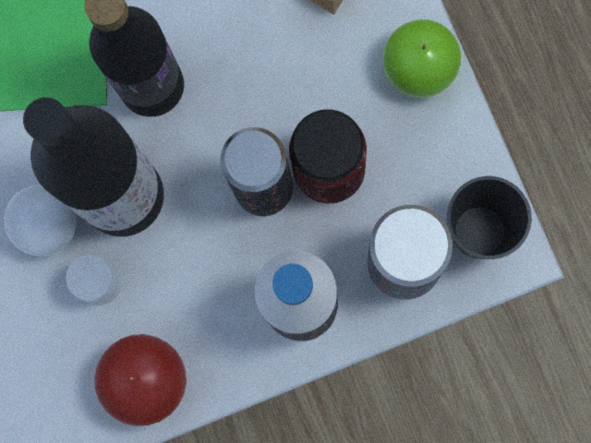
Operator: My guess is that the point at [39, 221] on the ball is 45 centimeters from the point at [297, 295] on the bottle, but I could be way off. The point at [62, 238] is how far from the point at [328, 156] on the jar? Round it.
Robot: Straight line: 25 centimeters.
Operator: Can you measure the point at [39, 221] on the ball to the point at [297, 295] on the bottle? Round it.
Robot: I'd say 27 centimeters.
